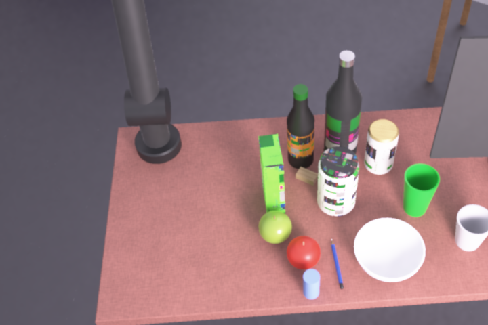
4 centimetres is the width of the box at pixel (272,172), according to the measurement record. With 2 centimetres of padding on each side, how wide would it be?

8 centimetres

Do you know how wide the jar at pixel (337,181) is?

7 centimetres

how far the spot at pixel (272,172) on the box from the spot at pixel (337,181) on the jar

12 centimetres

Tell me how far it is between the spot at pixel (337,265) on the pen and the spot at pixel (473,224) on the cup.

28 centimetres

